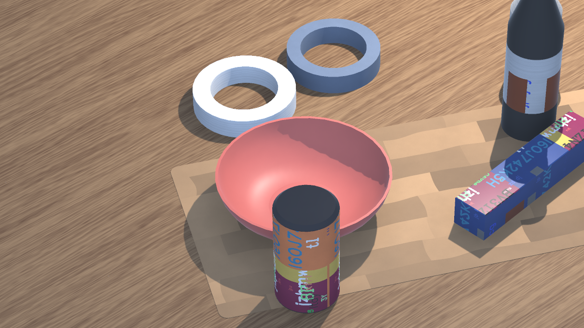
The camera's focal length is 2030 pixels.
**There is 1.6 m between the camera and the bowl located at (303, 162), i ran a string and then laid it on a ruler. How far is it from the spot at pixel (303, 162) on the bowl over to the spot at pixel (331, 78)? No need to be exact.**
The straight-line distance between the spot at pixel (303, 162) on the bowl and the spot at pixel (331, 78) is 0.1 m.

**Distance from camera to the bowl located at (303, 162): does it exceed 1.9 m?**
no

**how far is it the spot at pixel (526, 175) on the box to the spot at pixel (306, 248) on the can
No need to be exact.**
Going straight from the spot at pixel (526, 175) on the box to the spot at pixel (306, 248) on the can covers 0.2 m.

